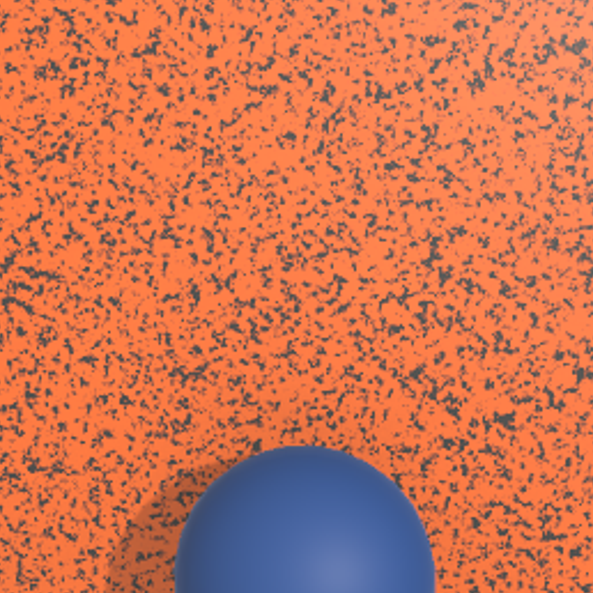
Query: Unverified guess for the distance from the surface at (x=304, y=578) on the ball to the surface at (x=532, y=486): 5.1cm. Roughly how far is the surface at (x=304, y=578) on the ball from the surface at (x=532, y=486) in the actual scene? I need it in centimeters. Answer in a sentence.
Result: The surface at (x=304, y=578) on the ball and the surface at (x=532, y=486) are 6.3cm apart.
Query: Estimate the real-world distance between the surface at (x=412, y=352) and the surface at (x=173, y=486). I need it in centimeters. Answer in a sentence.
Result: From the surface at (x=412, y=352) to the surface at (x=173, y=486) it is 5.5cm.
